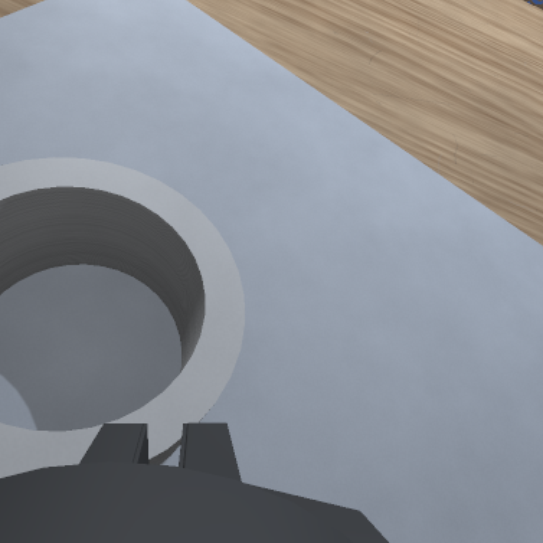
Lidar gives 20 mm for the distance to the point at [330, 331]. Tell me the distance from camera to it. That 20 mm doesn't fit this picture. I'd estimate 20 cm.
